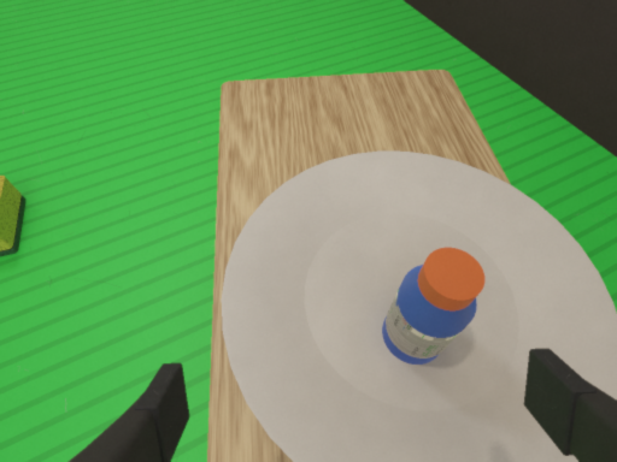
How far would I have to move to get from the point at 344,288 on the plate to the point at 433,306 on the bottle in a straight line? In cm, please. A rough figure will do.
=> 10 cm
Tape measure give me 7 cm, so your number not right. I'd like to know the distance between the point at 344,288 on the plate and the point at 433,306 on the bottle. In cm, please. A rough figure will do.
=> 7 cm
